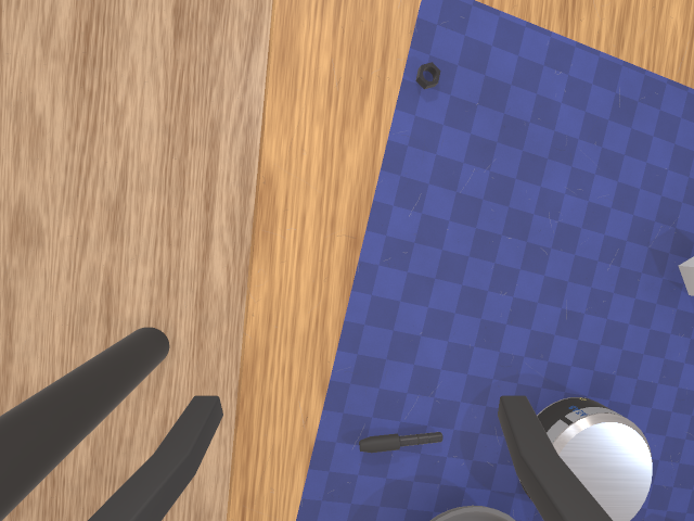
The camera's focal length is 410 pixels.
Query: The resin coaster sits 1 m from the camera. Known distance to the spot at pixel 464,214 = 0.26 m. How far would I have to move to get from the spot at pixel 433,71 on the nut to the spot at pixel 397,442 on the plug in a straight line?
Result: I get 0.231 m.
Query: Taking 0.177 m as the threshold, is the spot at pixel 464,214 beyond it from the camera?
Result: Yes
